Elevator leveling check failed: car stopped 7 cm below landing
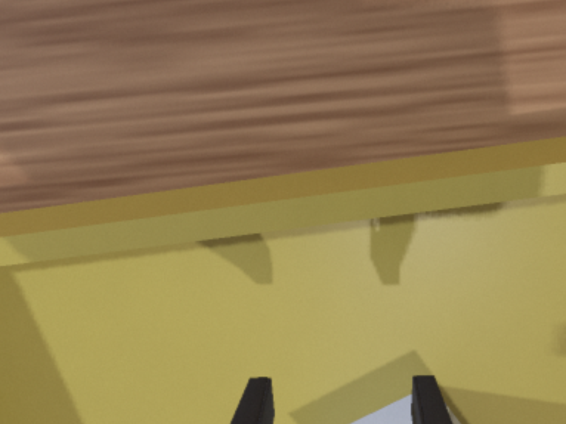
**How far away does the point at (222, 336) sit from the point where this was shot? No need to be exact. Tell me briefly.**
15 cm.

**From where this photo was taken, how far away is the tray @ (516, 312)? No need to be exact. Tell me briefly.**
Roughly 13 cm.

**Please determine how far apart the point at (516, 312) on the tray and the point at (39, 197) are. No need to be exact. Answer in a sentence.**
It comes to 15 cm.

